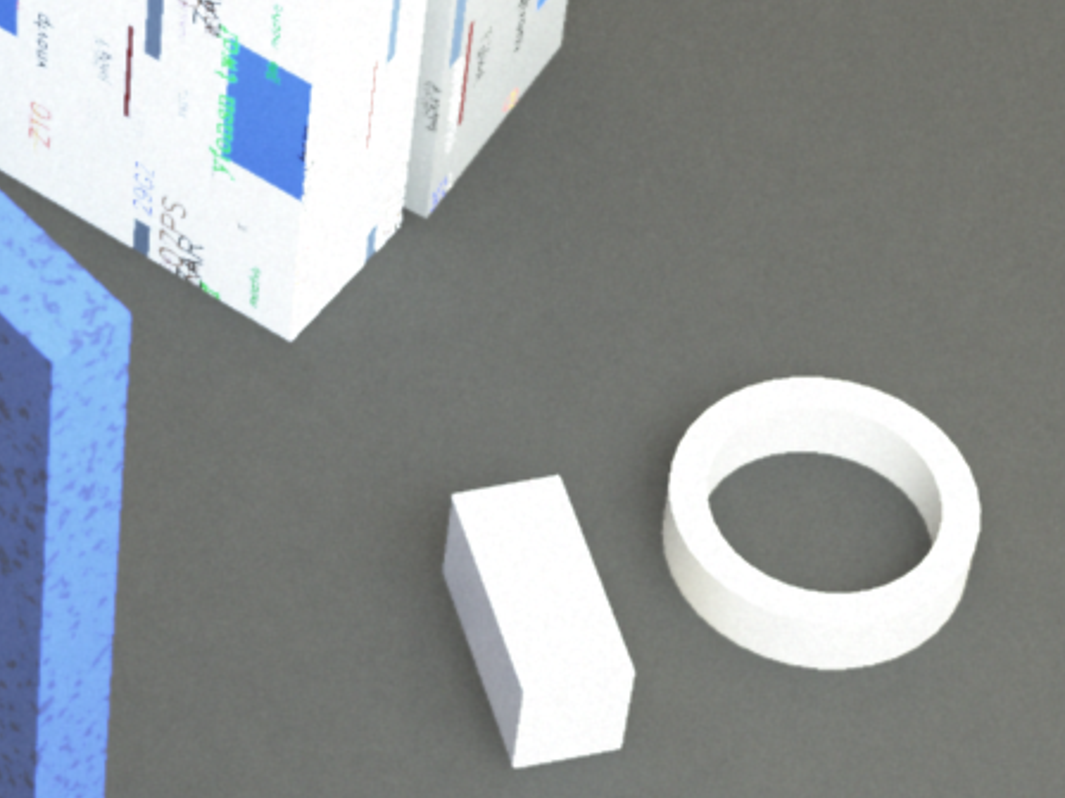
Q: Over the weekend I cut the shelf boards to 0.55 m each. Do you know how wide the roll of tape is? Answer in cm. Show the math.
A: Depth ≈ 173.5 cm
Edge pixels: (670, 486), (968, 560)
Apparent span = √((968 - 670)² + (560 - 486)²) = 307 px
Focal length ≈ 5460 px
True span = depth · apparent span / focal length = 173.5 · 307 / 5460 = 9.8 cm
